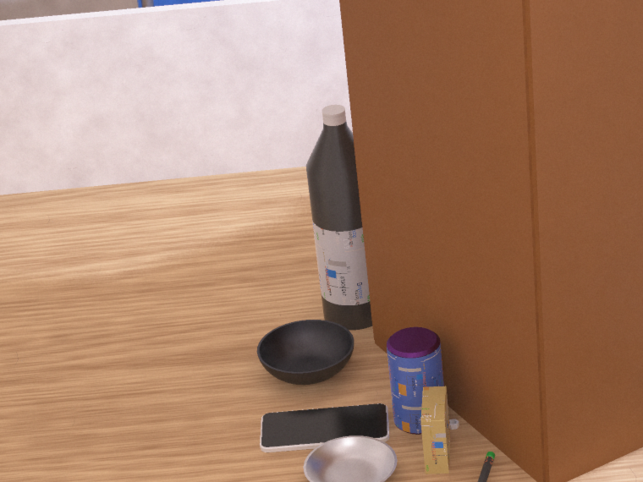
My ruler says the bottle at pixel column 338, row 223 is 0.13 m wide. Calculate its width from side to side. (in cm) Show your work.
Actual size = 13.0 cm (from the question)
No estimate is needed, so the answer is 13.0 cm.
